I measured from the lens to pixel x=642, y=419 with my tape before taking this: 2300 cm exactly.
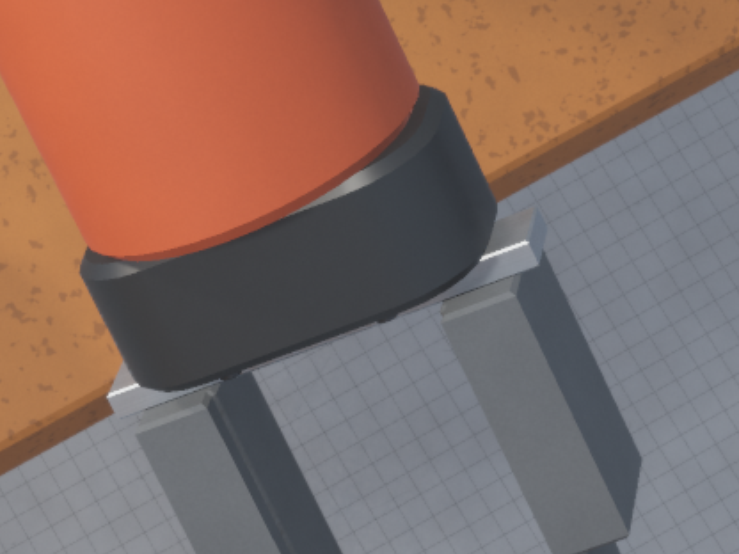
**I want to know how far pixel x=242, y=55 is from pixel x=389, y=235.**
Around 48 mm

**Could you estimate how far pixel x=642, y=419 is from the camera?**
About 2258 mm, going by the photo. Is 2300 cm a typo?

